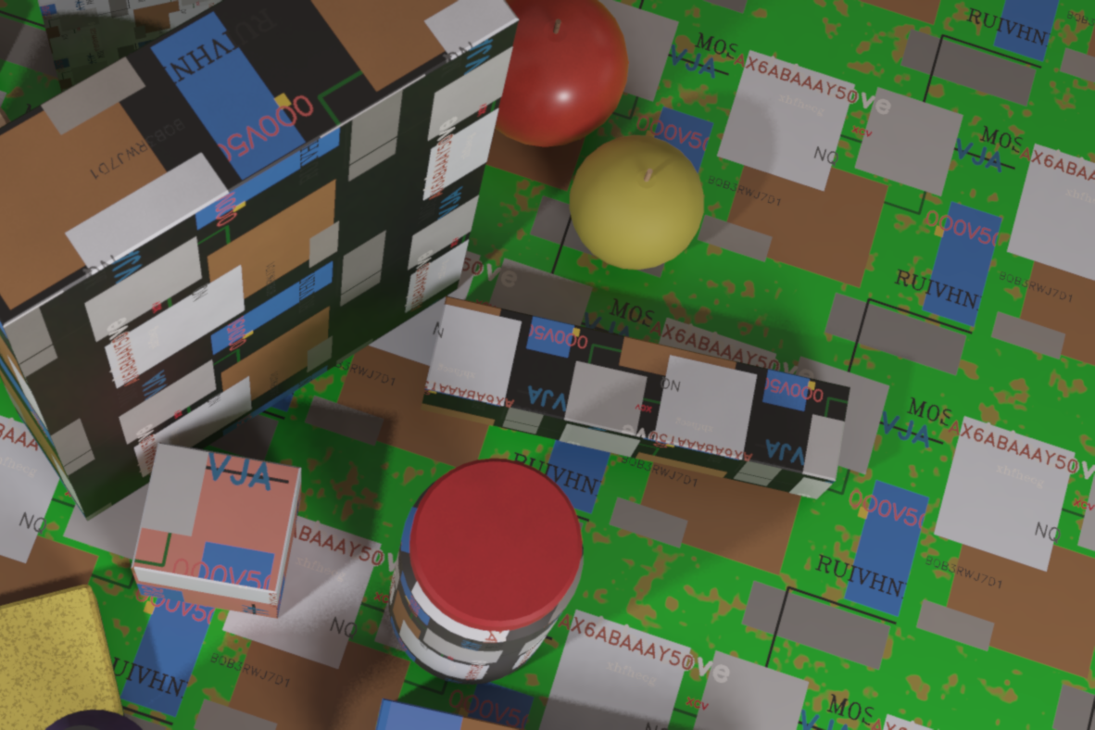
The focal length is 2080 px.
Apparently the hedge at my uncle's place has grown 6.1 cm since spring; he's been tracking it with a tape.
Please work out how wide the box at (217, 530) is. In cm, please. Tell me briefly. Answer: I'd estimate 6.6 cm.
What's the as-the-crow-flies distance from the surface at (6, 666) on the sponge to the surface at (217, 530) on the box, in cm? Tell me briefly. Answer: 11 cm or so.
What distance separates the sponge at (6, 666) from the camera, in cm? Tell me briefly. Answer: Close to 90.7 cm.
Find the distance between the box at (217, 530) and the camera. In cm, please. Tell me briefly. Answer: I'd estimate 90.2 cm.
